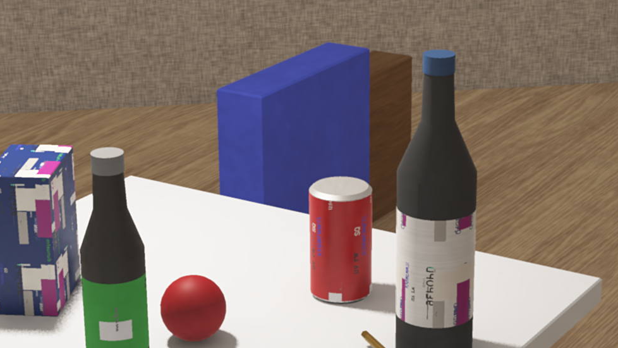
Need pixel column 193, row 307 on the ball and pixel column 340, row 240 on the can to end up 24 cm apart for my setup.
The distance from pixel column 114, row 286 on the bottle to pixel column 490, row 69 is 390 cm.
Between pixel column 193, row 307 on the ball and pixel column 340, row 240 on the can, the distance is 18 cm.
